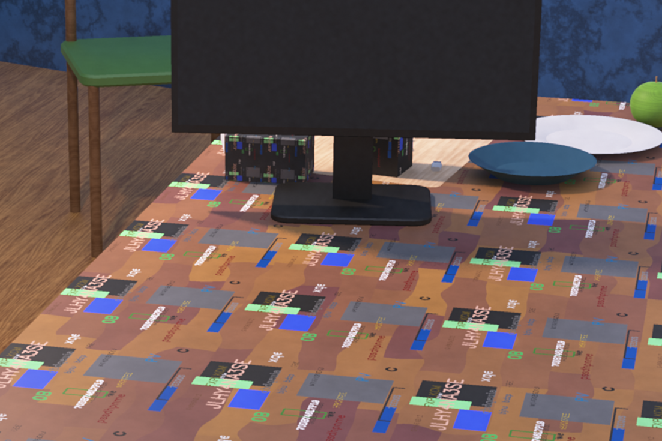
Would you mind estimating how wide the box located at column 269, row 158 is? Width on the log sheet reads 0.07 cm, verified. 0.07 cm can't be right. It looks like about 0.07 m.
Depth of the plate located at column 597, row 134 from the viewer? roughly 3.13 m
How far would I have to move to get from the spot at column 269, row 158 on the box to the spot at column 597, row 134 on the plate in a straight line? roughly 0.59 m
